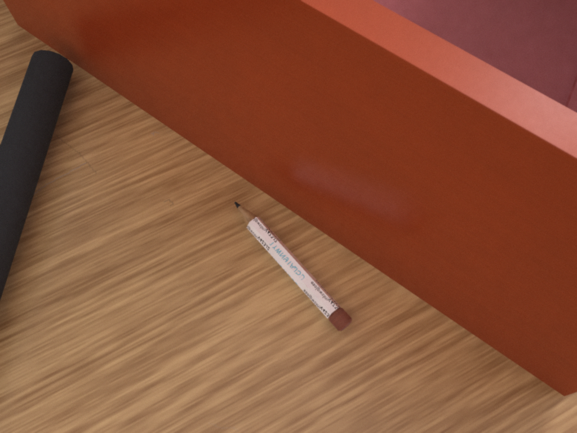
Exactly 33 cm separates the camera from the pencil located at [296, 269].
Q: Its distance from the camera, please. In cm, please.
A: 33 centimetres
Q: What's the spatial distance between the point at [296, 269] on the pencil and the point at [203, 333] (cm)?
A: Approximately 5.9 centimetres
